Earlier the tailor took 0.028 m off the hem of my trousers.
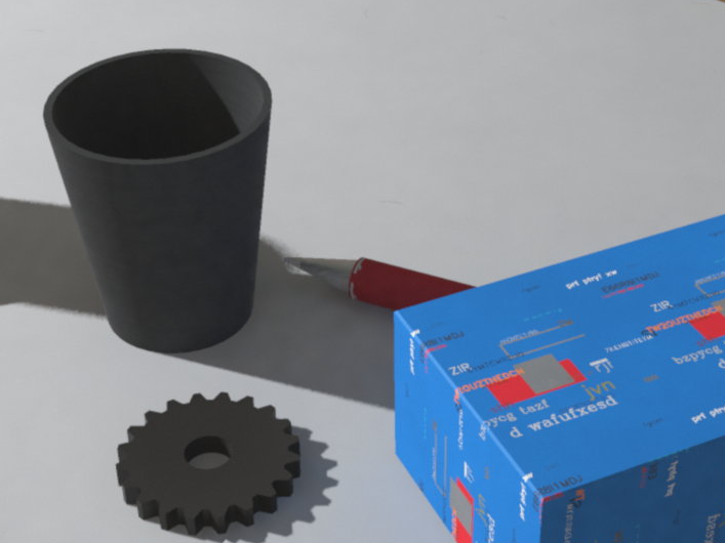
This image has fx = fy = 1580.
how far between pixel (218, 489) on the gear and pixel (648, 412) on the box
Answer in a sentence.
I'd say 0.143 m.
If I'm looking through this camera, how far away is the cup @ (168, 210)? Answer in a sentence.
The depth is 0.532 m.
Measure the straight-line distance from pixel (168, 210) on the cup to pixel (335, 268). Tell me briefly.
approx 0.089 m
